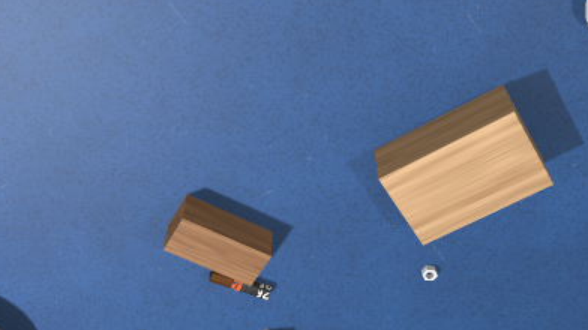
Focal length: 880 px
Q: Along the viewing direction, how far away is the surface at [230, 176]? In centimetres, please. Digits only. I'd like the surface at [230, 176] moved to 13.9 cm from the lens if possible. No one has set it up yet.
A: 58.6
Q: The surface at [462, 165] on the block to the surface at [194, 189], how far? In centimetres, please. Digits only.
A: 17.9
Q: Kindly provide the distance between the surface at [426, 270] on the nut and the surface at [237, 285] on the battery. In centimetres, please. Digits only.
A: 13.5
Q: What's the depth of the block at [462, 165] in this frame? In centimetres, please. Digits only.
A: 54
